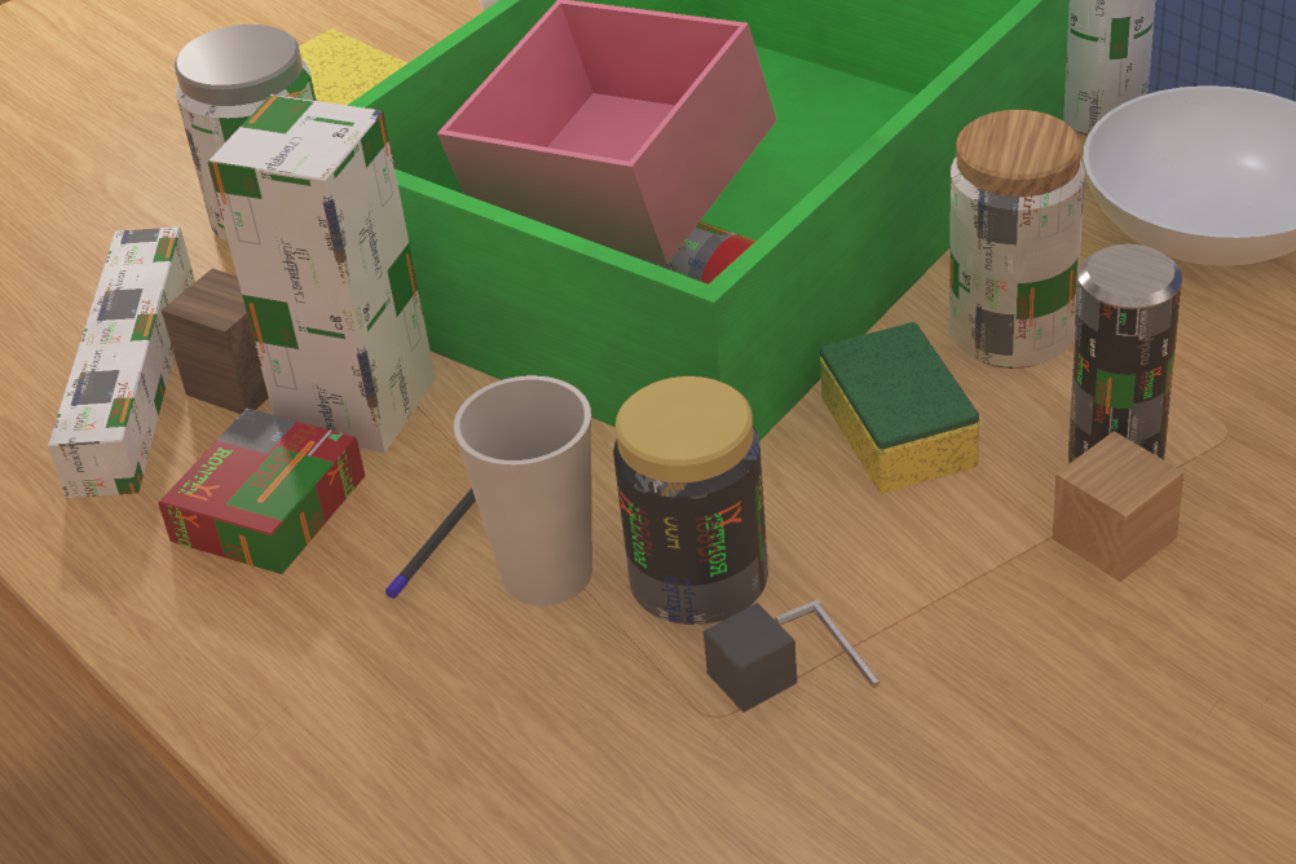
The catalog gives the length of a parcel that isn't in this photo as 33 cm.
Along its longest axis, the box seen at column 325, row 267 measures 19 cm.
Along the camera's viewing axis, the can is 110 cm out.
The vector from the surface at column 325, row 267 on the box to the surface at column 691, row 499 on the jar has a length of 25 cm.
